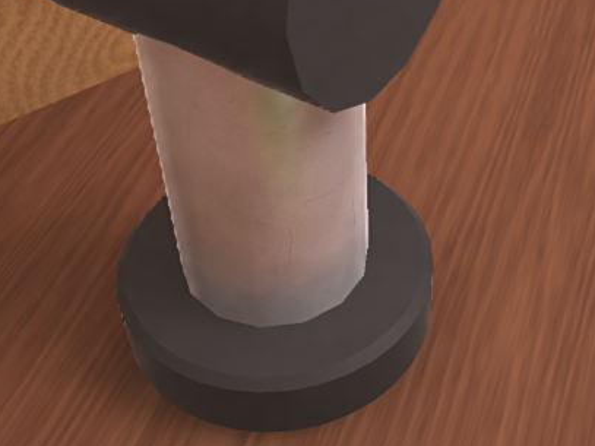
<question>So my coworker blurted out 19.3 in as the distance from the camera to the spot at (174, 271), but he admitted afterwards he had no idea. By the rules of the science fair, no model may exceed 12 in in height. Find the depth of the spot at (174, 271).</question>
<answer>16.3 in</answer>
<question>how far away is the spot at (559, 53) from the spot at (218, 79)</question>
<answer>12.4 in</answer>
